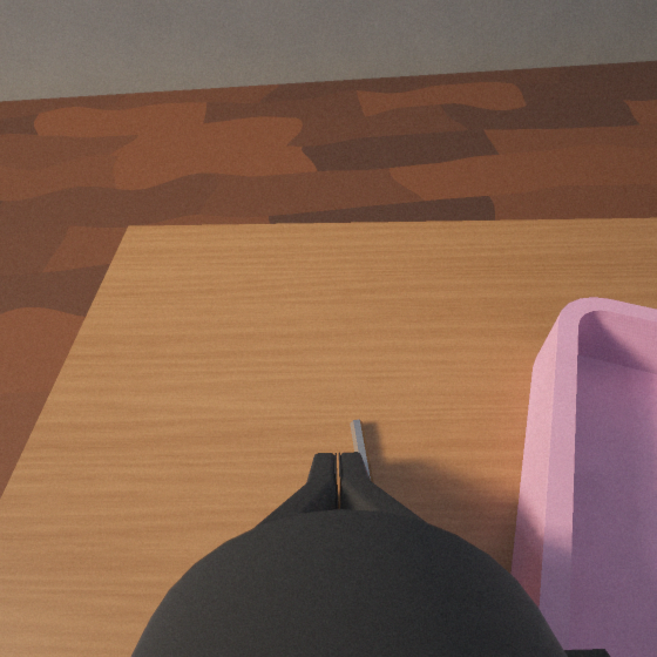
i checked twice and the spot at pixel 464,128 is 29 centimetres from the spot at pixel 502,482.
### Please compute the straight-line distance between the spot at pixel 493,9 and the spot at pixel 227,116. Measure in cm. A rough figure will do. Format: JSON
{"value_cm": 29}

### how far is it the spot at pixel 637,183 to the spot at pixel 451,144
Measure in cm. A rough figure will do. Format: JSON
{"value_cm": 13}

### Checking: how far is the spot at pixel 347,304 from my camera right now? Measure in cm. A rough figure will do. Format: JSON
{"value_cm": 24}

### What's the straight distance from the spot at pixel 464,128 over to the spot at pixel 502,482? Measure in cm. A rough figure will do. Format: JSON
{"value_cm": 29}

